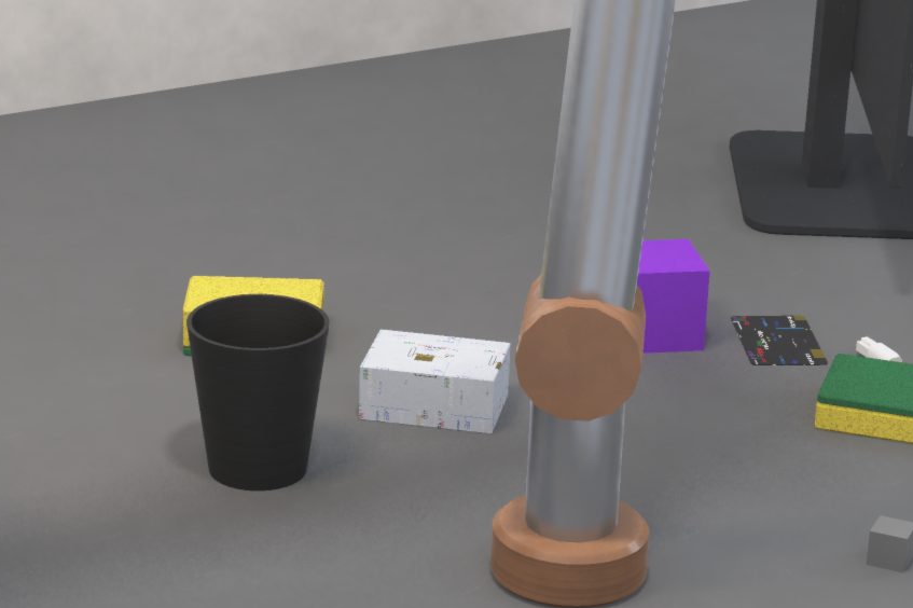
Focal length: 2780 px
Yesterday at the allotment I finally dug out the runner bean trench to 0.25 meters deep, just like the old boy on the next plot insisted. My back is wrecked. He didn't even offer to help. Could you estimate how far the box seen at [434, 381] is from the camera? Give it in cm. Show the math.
Actual span ≈ 10.0 cm
Endpoints: (360, 373), (508, 389)
Span in pixels = sqrt((508 - 360)^2 + (389 - 373)^2) = 149 px
Depth = focal length * actual span / span in pixels = 2780 * 10.0 / 149 = 186.6 cm
